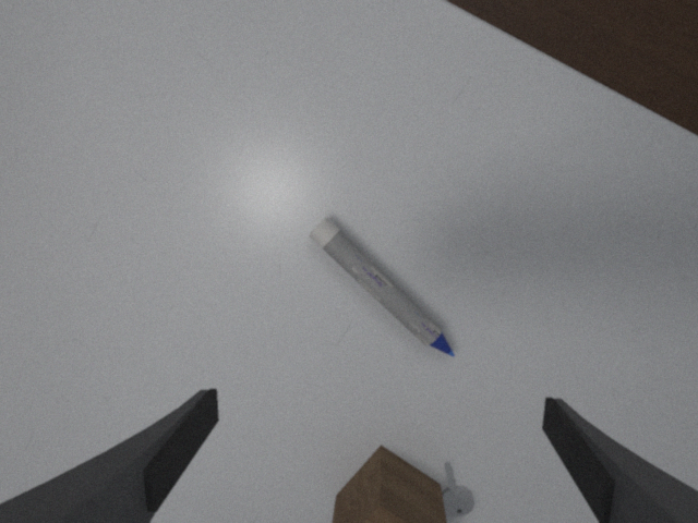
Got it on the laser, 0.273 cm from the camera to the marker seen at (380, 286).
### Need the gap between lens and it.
That 0.273 cm doesn't fit this picture. I'd estimate 0.273 m.

